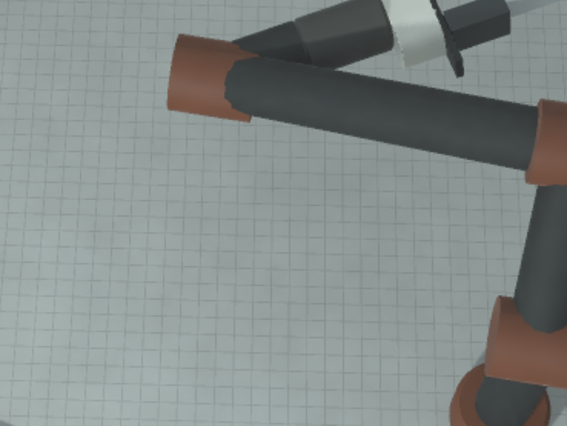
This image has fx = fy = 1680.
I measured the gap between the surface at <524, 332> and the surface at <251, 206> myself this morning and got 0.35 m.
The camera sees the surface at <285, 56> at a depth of 1.322 m.
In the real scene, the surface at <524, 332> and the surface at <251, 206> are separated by 0.35 m, point to point.
